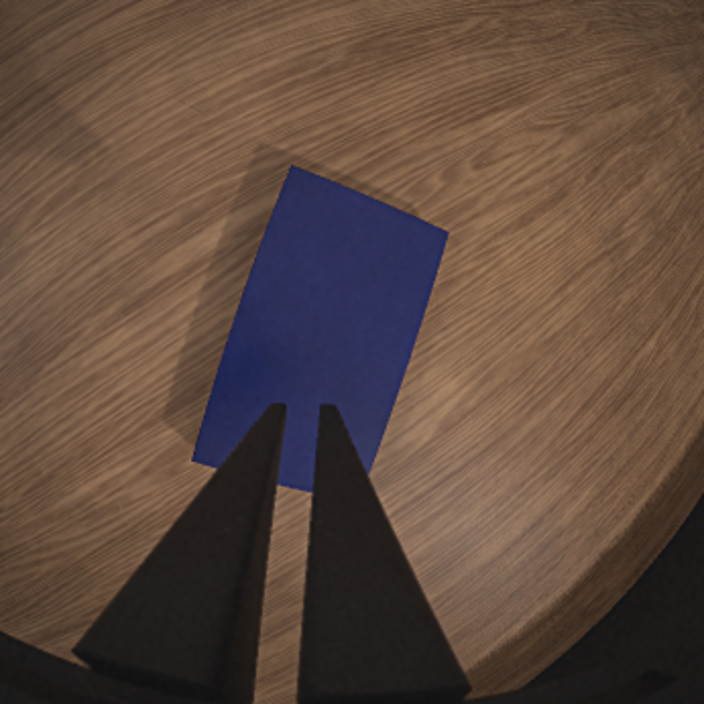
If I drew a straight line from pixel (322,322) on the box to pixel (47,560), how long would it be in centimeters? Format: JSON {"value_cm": 25}
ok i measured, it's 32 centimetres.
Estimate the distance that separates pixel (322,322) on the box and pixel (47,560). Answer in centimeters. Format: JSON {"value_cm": 32}
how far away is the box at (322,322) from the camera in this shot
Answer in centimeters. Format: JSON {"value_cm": 26.9}
